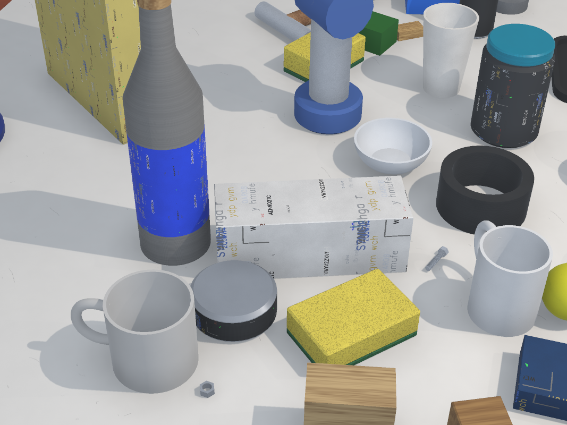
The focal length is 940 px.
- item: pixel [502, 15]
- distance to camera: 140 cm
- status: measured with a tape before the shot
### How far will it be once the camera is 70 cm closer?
It works out to 70 cm.

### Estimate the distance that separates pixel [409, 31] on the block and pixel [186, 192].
54.9 cm

